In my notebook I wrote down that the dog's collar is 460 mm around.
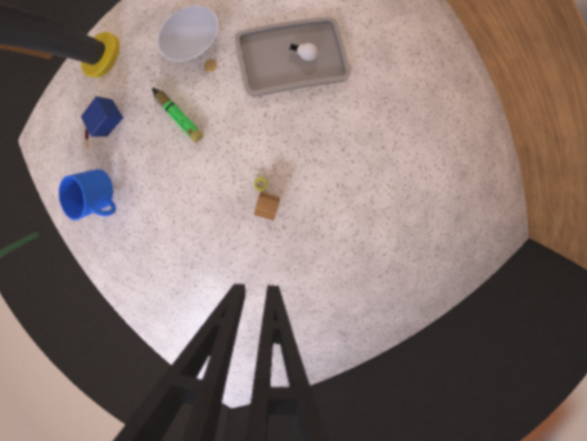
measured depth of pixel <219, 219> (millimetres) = 373
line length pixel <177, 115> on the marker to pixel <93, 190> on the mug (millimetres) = 188
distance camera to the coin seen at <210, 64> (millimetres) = 296
